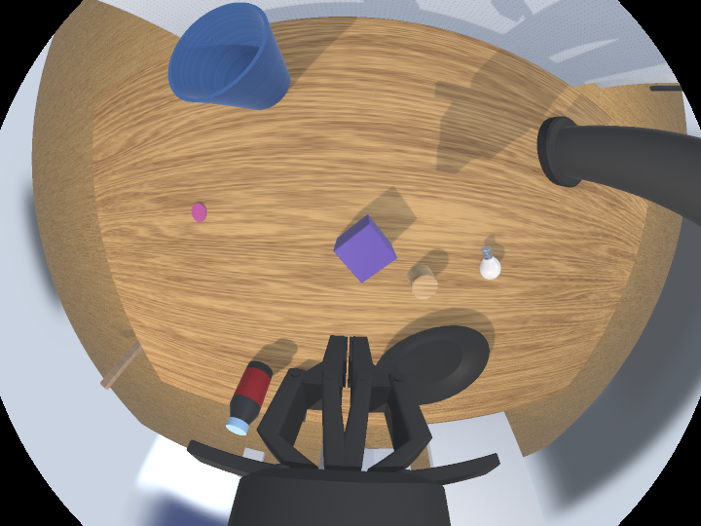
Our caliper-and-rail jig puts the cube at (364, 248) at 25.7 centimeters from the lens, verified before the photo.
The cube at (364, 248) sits 25.7 centimeters from the camera.
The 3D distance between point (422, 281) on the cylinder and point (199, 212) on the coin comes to 33.4 centimeters.
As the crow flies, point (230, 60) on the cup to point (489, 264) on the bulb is 42.7 centimeters.
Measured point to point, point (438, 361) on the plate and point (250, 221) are 39.8 centimeters apart.
